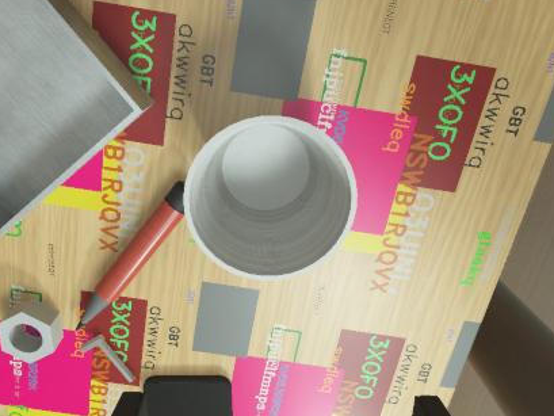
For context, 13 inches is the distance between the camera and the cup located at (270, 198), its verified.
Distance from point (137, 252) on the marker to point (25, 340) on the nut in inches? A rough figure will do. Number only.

5

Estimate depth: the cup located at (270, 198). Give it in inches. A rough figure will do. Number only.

13

